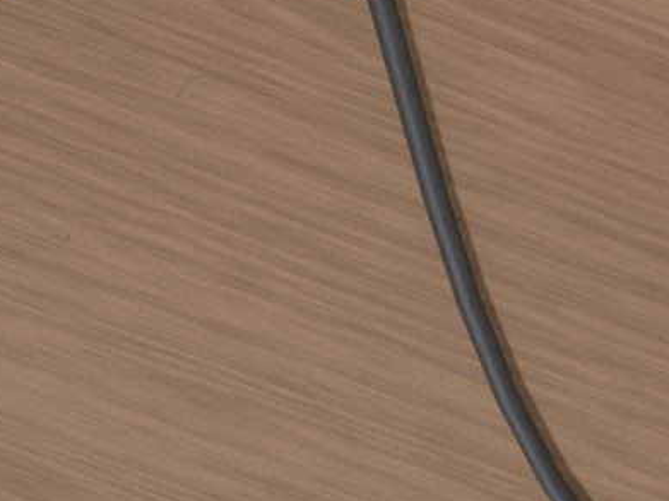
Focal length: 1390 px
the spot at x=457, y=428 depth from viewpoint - 226 millimeters
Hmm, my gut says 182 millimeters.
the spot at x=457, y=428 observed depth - 226 millimeters
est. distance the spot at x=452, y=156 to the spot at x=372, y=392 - 44 millimeters
